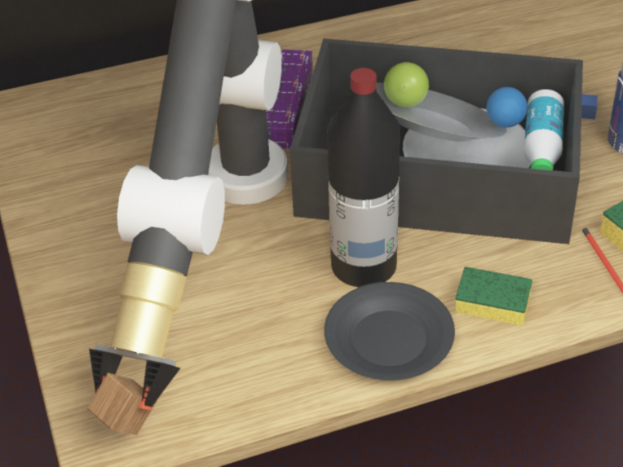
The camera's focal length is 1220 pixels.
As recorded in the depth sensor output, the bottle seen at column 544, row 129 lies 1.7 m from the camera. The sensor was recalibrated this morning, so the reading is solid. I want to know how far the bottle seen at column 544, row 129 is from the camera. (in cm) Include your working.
Distance from the camera ~ 170.0 cm (as stated)
So the depth is 170.0 cm.
